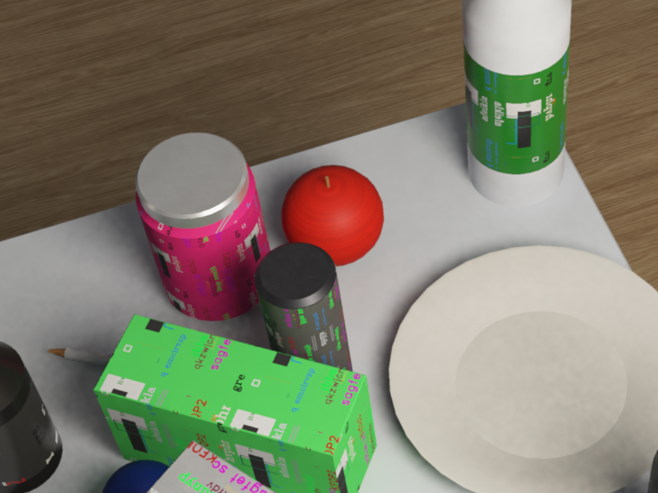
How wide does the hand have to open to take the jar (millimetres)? 81mm.
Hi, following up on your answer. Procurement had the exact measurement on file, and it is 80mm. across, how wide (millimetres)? 80mm.
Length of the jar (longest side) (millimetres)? 141mm.
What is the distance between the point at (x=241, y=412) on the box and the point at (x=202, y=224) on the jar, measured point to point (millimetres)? 139mm.
